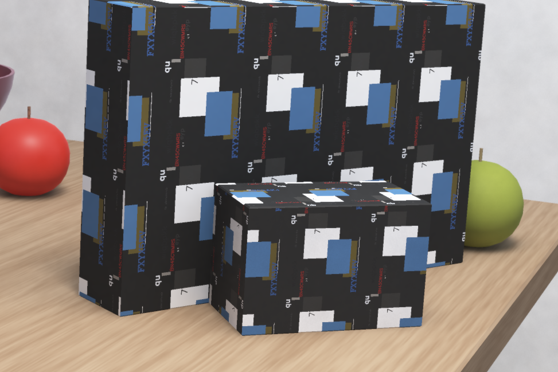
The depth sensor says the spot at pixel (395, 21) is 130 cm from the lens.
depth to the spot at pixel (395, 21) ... 130 cm
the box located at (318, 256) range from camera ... 115.7 cm
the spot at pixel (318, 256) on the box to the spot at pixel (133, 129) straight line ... 18 cm
